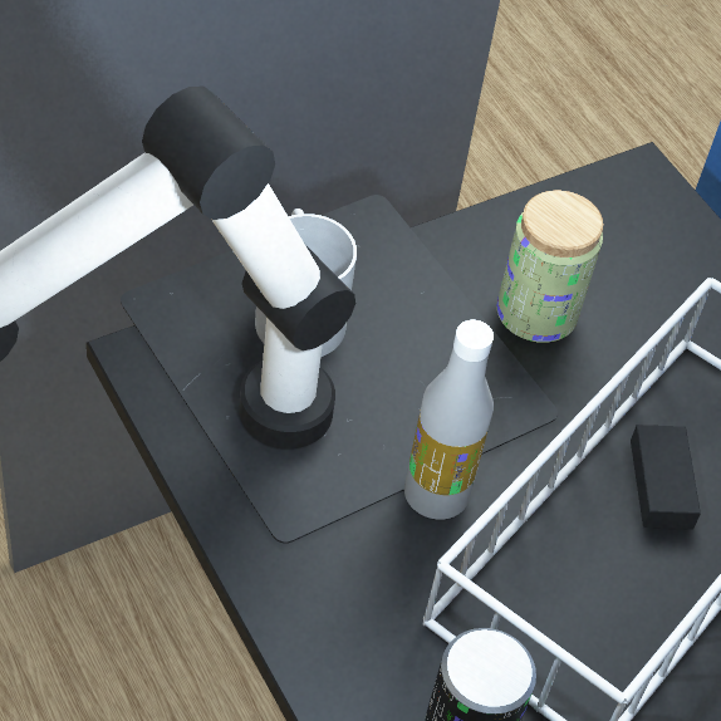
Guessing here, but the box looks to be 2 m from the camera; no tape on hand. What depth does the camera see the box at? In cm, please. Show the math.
True size: about 9.9 cm
Opposite edges: (657, 425), (672, 527)
Size in pixels = sqrt((672 - 657)^2 + (527 - 425)^2) = 103 px
Focal length: about 1710 px
Distance from the camera = focal length * true size / size in pixels = 1710 * 9.9 / 103 = 164.4 cm
